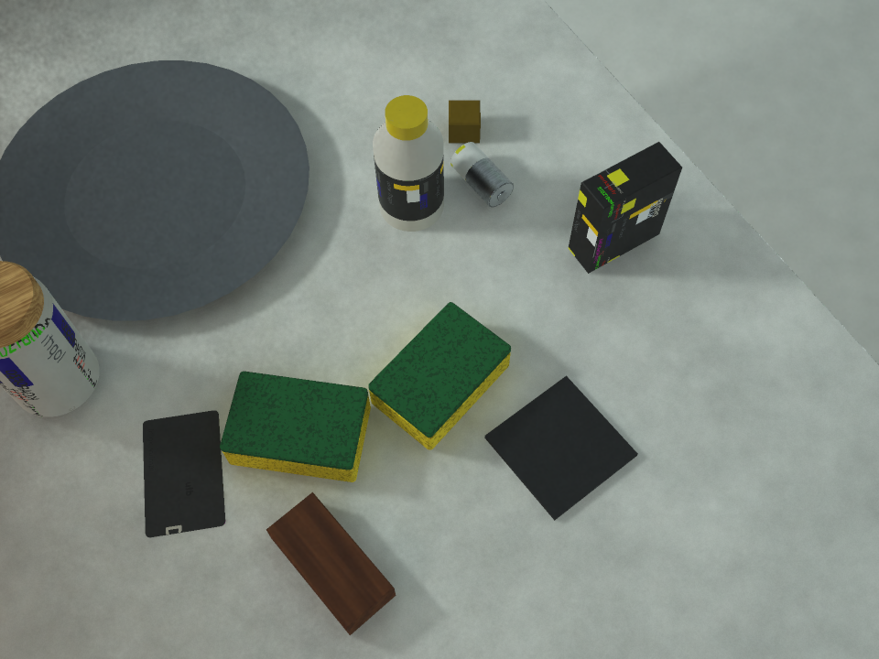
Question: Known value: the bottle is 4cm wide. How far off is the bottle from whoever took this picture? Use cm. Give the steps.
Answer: Physical size ≈ 4.0 cm (your figure)
Endpoints: (375, 165), (443, 161)
Size in pixels = √((443 - 375)² + (165 - 161)²) = 68 px
Focal length ≈ 980 px
Distance from the camera = focal length · physical size / size in pixels = 980 · 4.0 / 68 = 57.6 cm
